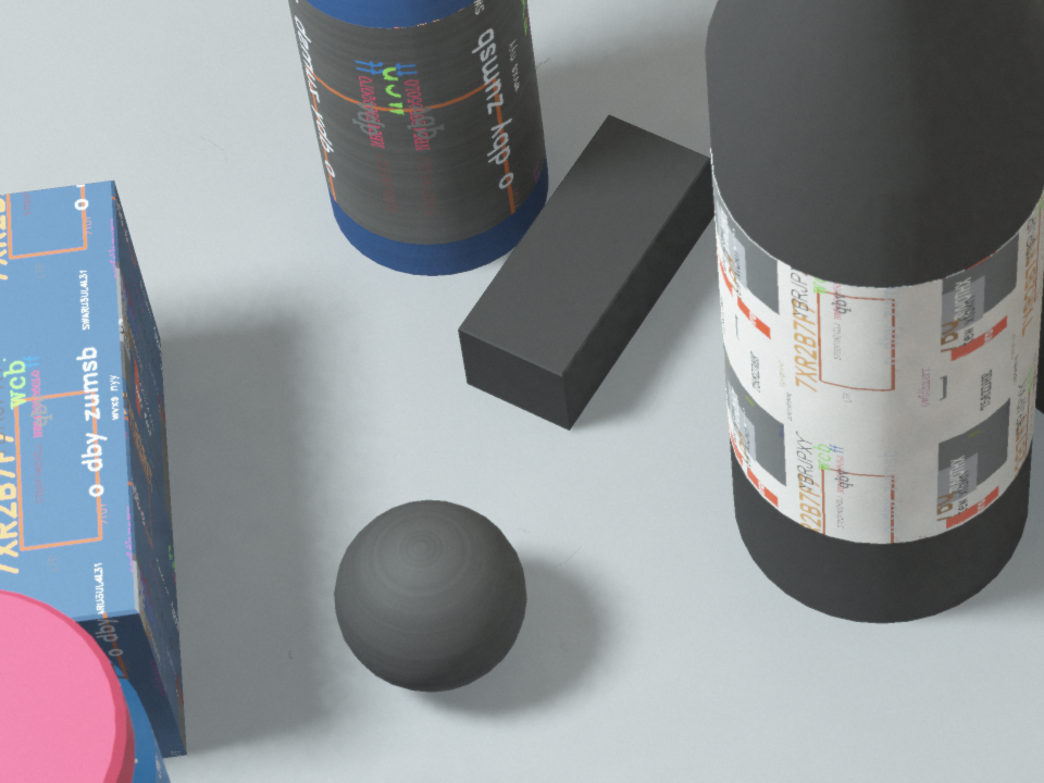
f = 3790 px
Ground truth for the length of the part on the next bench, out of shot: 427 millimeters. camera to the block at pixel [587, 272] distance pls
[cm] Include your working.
Real span ≈ 8.2 cm
Endpoints: (501, 398), (673, 143)
Span in pixels = √((673 - 501)² + (398 - 143)²) = 308 px
Depth = focal length × real span / span in pixels = 3790 × 8.2 / 308 = 100.9 cm
